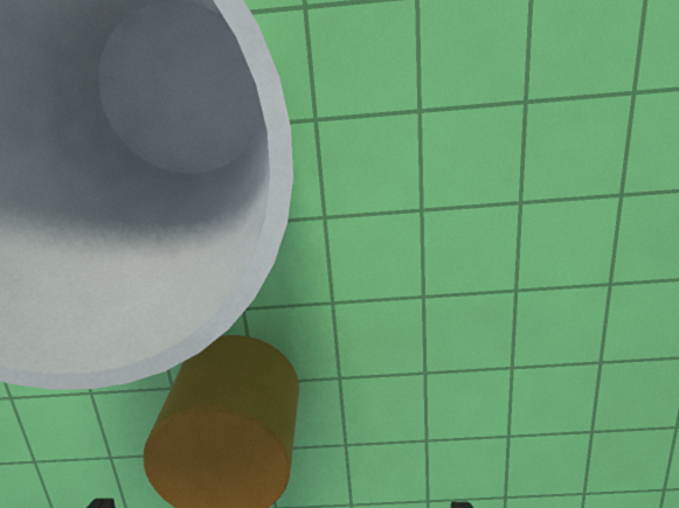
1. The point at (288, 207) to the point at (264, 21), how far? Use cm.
8.9 cm
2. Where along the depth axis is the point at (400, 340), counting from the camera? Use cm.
17.7 cm
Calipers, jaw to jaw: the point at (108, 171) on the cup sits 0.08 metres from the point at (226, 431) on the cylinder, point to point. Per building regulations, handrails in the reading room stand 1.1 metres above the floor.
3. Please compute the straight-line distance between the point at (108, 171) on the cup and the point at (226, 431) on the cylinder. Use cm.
8 cm
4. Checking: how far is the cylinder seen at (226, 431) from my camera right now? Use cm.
15.3 cm
